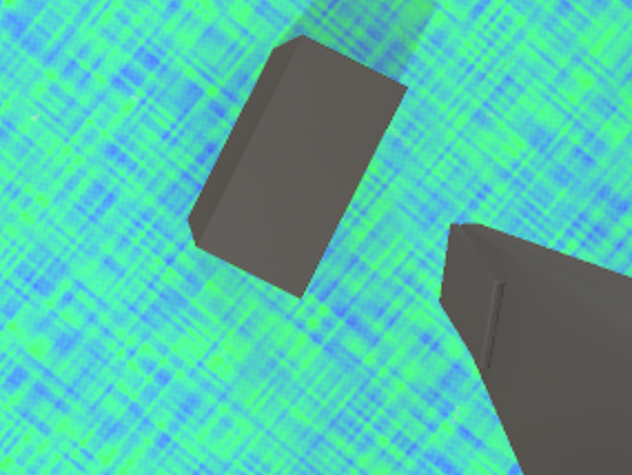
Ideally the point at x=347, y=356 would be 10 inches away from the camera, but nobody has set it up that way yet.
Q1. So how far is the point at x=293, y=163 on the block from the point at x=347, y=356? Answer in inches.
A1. They're about 3.8 inches apart.

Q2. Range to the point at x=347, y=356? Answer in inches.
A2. About 11.2 inches.

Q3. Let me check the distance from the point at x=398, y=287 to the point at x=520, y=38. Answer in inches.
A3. I get 3.9 inches.

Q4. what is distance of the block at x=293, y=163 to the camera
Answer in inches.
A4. The camera is 8.5 inches from the block at x=293, y=163.

